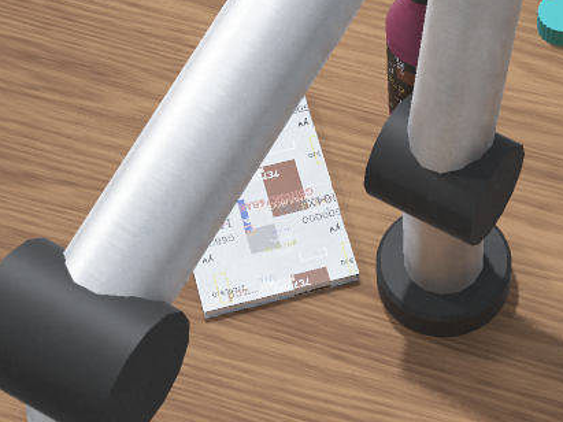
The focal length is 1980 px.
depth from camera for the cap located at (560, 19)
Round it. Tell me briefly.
175 centimeters, roughly.

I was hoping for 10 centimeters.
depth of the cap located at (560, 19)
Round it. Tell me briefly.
About 175 centimeters.

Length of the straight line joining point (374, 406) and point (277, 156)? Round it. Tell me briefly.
The distance is about 25 centimeters.

